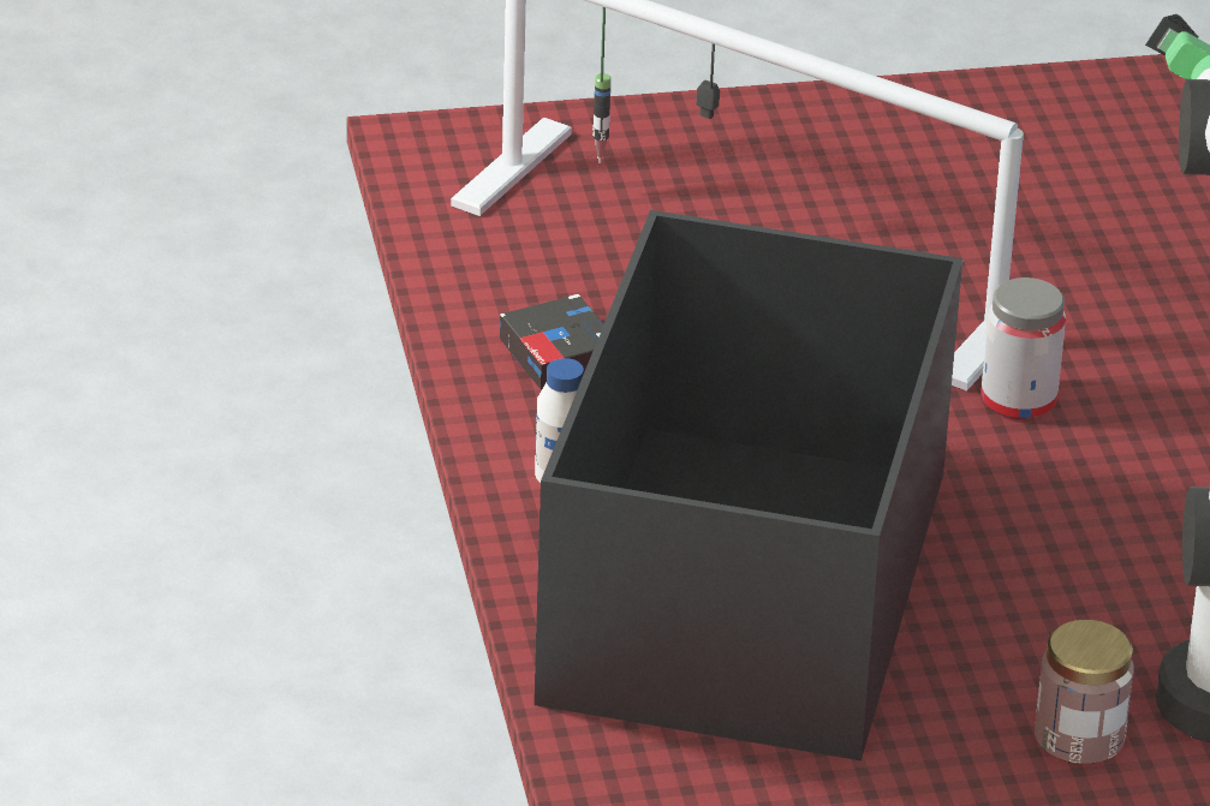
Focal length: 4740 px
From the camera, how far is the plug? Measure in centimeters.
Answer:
415 centimeters.
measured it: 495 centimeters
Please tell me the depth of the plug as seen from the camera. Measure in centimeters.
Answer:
495 centimeters.
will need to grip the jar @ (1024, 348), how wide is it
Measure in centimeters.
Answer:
8 centimeters.
